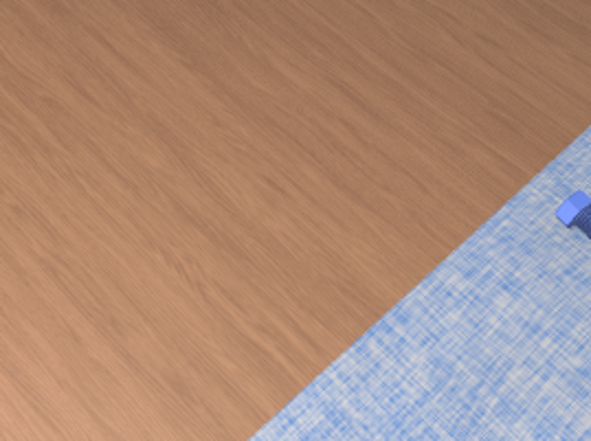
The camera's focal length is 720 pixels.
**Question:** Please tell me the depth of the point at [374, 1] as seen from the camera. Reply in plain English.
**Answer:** The point at [374, 1] is at a depth of 155.1 cm.

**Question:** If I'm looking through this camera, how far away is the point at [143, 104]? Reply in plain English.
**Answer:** The depth of the point at [143, 104] is 143.5 cm.

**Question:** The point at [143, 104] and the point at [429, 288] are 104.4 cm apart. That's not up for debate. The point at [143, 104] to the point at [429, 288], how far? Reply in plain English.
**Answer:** Measured point to point, the point at [143, 104] and the point at [429, 288] are 104.4 cm apart.

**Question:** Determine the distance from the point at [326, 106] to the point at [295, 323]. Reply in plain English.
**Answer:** Straight-line distance, the point at [326, 106] to the point at [295, 323]: 45.6 cm.

